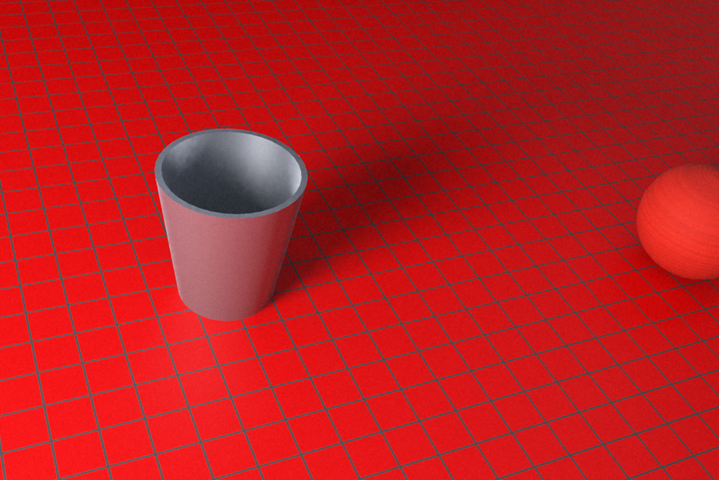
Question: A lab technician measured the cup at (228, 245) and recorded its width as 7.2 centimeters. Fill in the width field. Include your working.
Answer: True span ≈ 7.2 cm (from the question)
No estimate is needed, so the answer is 7.2 cm.
